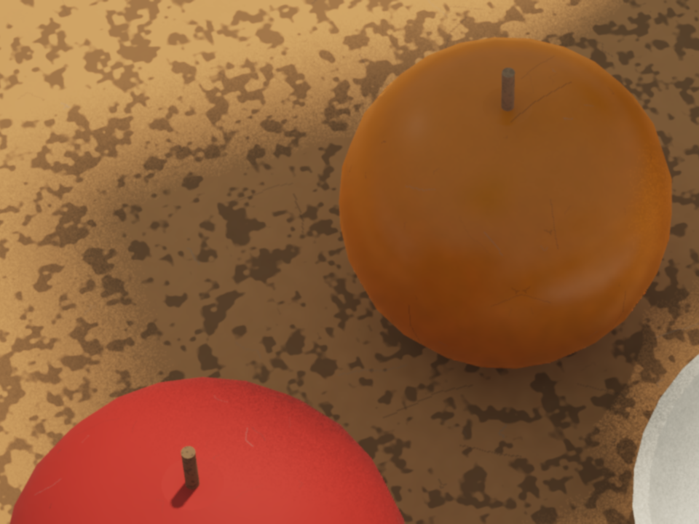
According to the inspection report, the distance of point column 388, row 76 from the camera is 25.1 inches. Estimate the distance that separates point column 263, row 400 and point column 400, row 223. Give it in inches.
2.2 inches
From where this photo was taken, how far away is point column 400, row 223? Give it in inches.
21.7 inches
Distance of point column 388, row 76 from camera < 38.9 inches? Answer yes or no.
yes
